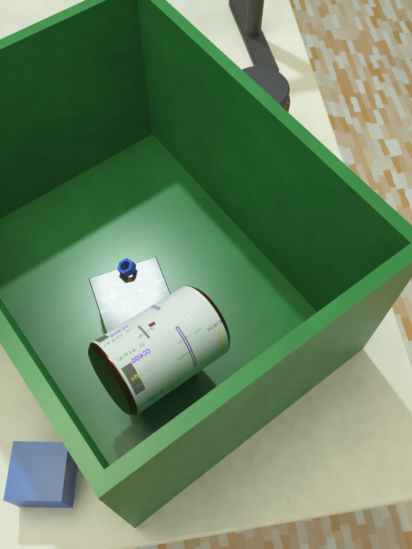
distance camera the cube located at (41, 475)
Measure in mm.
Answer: 522
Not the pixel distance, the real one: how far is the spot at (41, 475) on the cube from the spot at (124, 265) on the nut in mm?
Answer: 217
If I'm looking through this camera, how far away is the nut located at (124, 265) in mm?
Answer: 602
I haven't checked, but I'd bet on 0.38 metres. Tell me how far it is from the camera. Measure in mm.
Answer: 602
